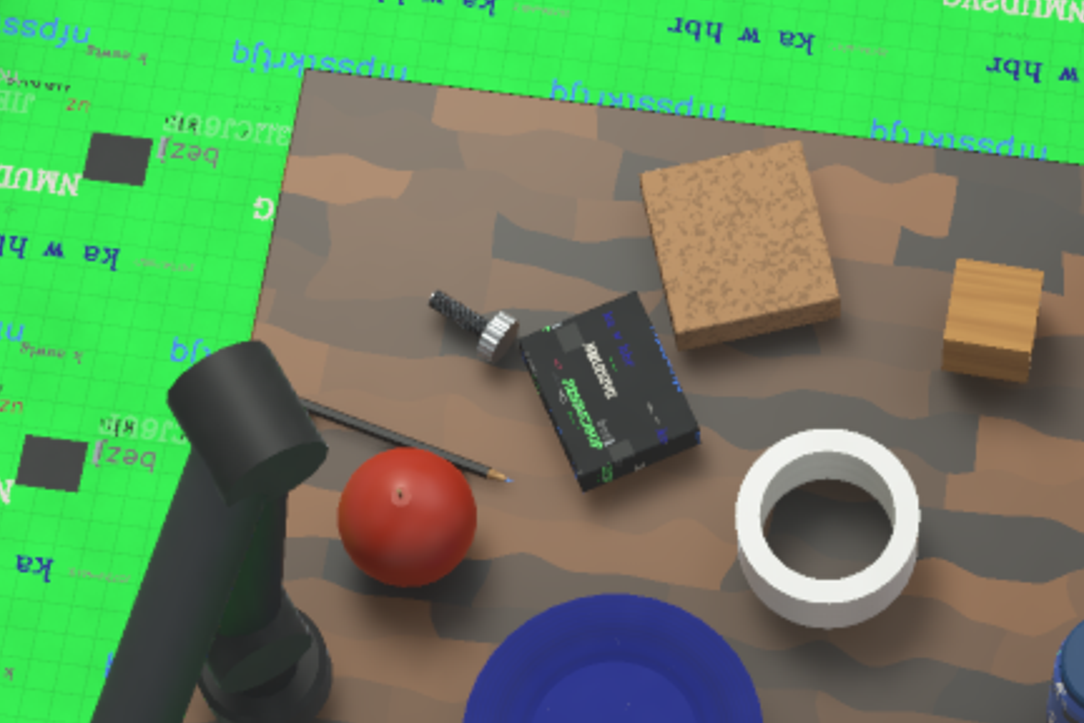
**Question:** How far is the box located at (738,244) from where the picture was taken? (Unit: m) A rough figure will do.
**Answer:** 2.3 meters

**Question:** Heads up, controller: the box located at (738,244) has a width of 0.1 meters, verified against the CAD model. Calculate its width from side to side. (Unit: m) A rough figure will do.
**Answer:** 0.1 meters

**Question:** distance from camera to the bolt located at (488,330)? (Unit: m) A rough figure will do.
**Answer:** 2.4 meters

